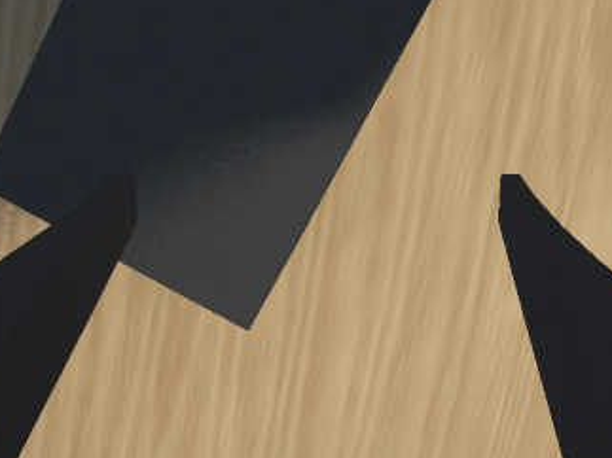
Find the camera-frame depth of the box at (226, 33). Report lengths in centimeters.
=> about 25.8 cm
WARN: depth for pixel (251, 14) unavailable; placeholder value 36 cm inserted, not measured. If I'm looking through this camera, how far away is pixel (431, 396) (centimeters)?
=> about 38.5 cm
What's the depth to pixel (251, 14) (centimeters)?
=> about 25.6 cm
